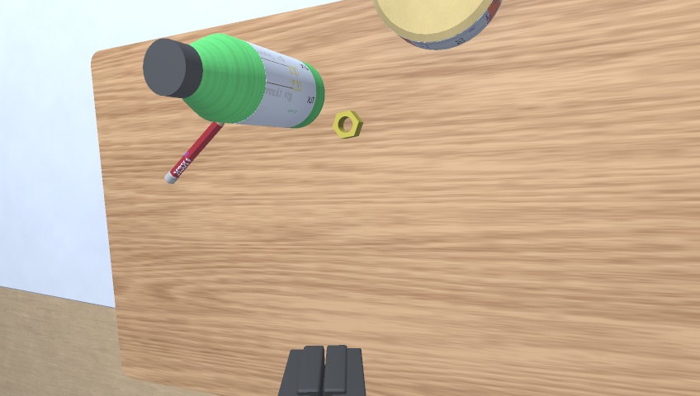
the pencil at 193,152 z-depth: 405 mm
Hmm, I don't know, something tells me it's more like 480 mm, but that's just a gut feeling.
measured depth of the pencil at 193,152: 405 mm
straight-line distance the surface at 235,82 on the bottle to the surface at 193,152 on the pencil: 160 mm
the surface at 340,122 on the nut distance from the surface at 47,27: 359 mm
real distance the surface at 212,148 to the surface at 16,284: 342 mm
